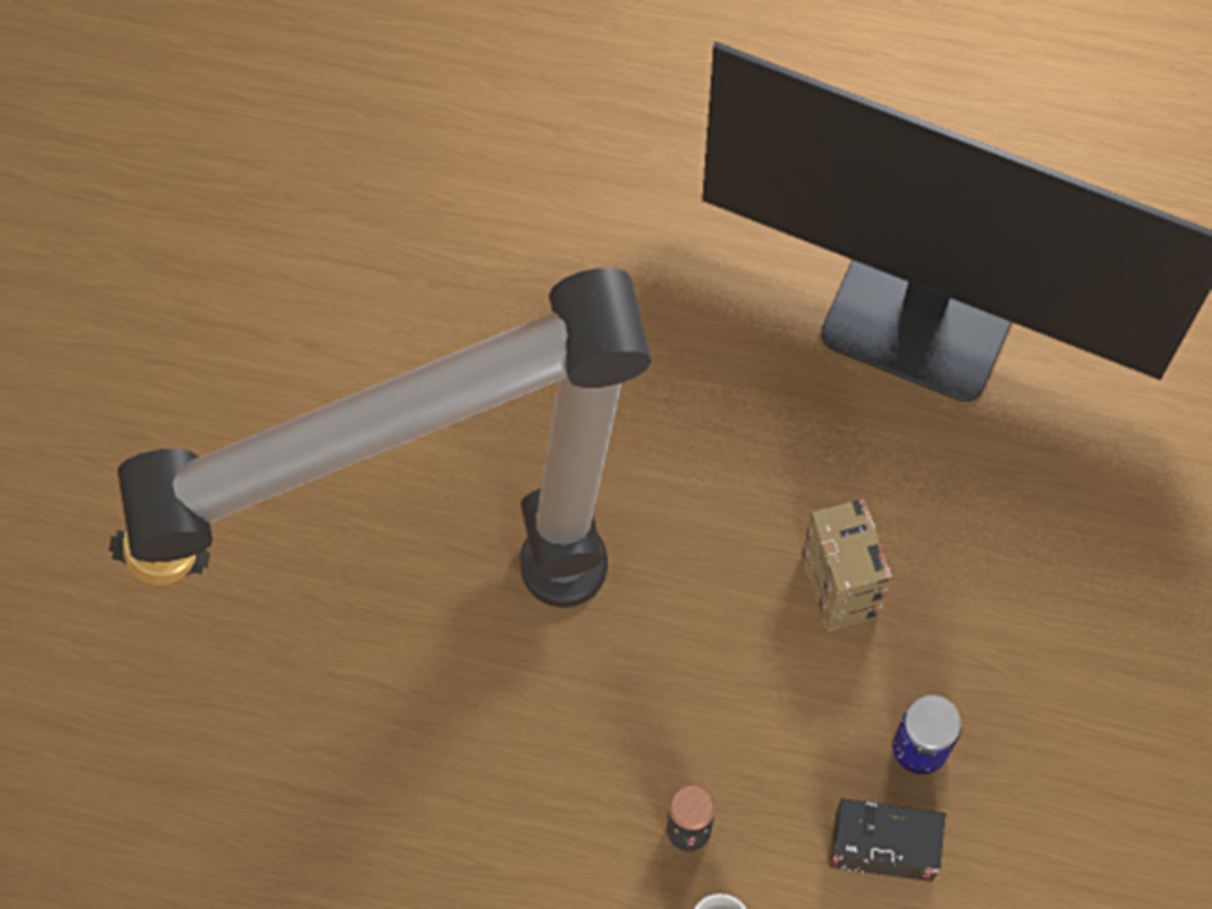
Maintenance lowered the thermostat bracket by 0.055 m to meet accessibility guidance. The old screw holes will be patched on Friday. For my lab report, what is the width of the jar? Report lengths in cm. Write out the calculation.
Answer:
Distance ≈ 269.6 cm
Opposite edges: (901, 722), (952, 747)
Size in the image = √((952 - 901)² + (747 - 722)²) = 57 px
Focal length ≈ 2350 px
Physical size = distance · size in the image / focal length = 269.6 · 57 / 2350 = 6.5 cm
